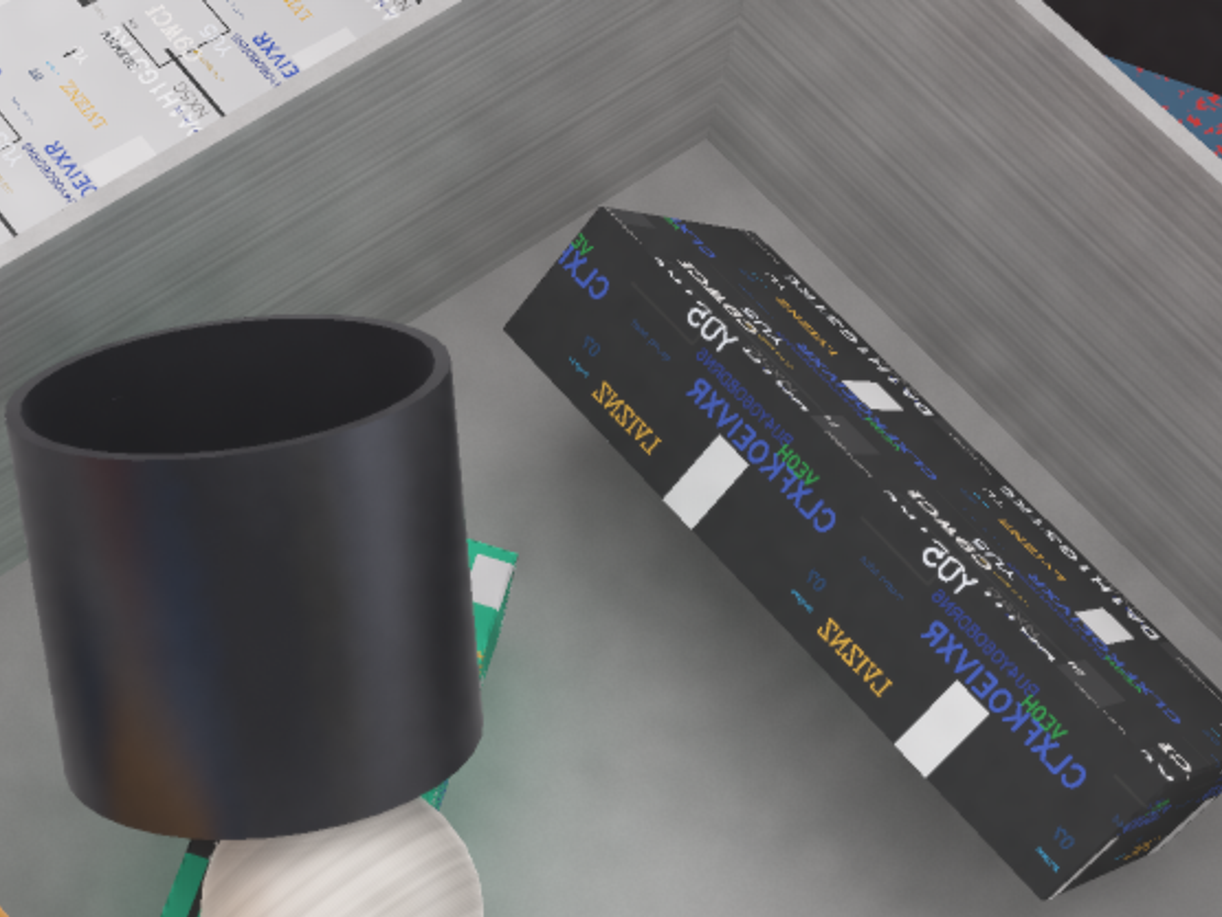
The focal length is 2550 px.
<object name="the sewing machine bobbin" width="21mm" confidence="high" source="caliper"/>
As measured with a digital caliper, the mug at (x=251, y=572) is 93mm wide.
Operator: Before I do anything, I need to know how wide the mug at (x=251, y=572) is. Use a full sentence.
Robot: The span of the mug at (x=251, y=572) from edge to edge is 93mm.
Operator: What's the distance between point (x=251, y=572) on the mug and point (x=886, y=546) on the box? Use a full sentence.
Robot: The segment joining point (x=251, y=572) on the mug and point (x=886, y=546) on the box has a length of 174mm.
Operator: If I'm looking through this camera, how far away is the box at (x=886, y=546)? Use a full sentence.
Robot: The distance from the camera to the box at (x=886, y=546) is 603mm.
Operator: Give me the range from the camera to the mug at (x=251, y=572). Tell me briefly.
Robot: The depth of the mug at (x=251, y=572) is 515mm.
